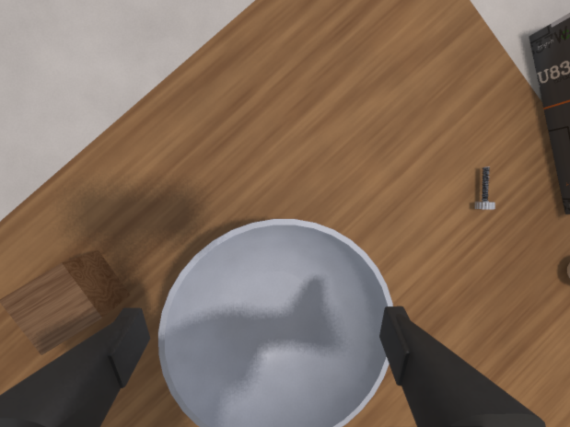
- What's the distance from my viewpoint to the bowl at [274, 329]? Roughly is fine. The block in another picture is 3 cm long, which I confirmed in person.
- Around 19 cm.
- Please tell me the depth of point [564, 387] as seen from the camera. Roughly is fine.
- 23 cm, roughly.
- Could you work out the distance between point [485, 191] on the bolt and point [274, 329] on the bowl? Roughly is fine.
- Somewhere around 18 cm.
